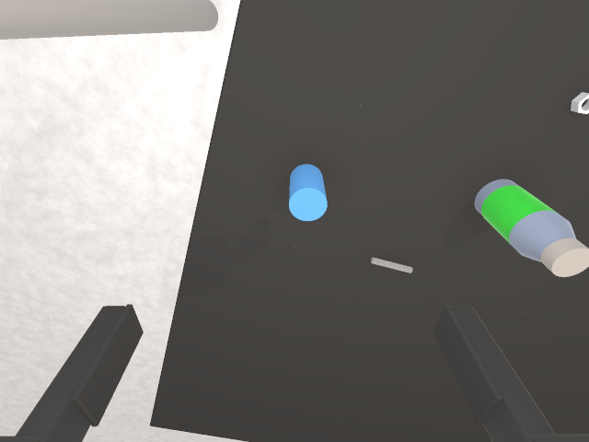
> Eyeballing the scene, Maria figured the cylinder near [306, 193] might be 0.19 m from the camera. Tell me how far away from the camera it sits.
0.26 m.
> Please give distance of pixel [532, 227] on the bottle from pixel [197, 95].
1.15 m.
